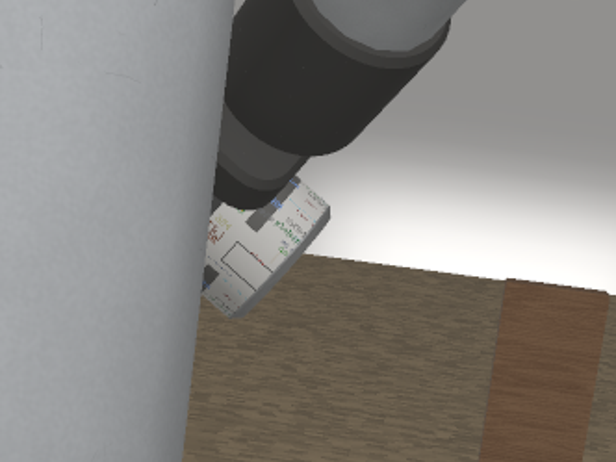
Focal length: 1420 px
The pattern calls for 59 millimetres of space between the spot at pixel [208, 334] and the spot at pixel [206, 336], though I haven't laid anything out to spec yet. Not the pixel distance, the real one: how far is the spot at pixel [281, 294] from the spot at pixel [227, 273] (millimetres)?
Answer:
3555
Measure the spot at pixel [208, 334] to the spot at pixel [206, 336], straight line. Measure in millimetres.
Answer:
18
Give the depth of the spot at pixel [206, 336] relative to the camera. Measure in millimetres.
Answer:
3749
